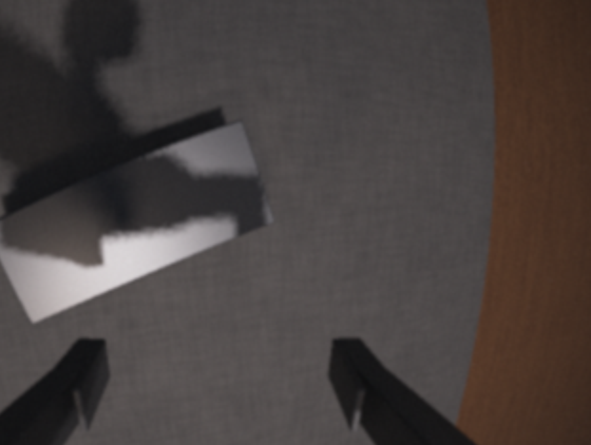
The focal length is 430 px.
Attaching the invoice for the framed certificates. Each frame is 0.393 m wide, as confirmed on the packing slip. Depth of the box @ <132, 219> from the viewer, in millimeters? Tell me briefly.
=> Close to 190 millimetres.
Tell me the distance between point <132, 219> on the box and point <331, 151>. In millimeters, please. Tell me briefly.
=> 140 millimetres
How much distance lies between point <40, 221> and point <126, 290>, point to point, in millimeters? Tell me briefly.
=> Roughly 79 millimetres.
